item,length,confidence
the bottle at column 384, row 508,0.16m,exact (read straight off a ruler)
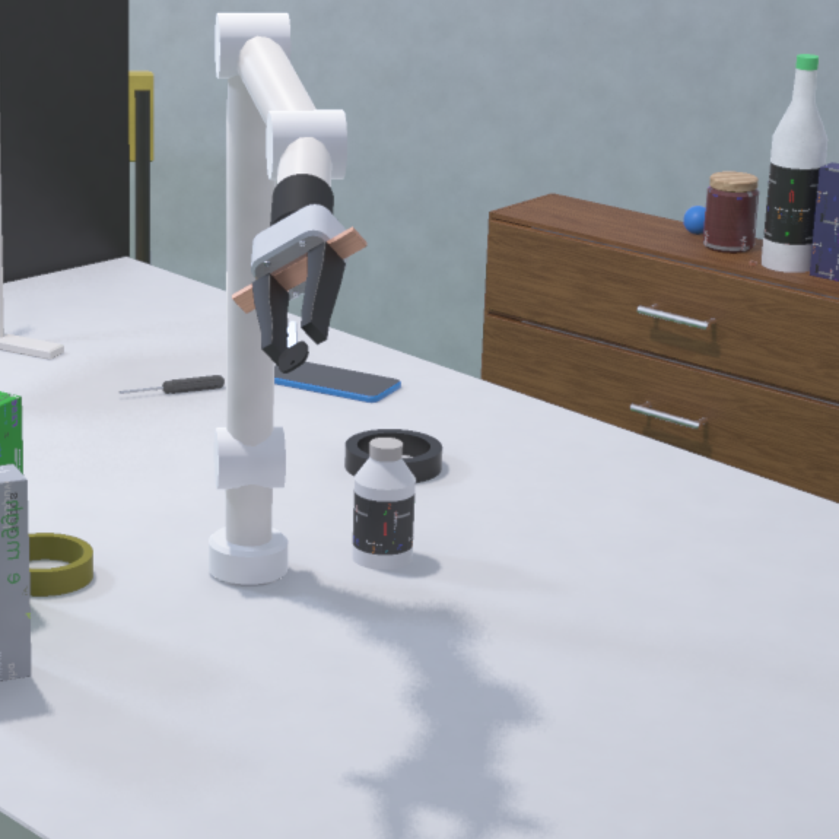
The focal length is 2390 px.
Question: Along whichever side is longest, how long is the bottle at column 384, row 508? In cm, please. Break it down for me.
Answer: Actual span = 16.0 cm, as given
Answer: 16.0 cm
